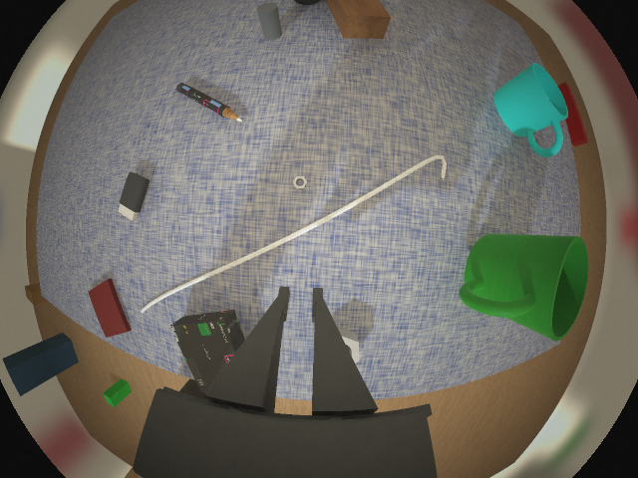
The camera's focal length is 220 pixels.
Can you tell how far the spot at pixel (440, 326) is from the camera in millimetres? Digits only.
173
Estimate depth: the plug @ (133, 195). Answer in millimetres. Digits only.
155
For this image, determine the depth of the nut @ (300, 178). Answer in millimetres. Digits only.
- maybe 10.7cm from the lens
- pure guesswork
163
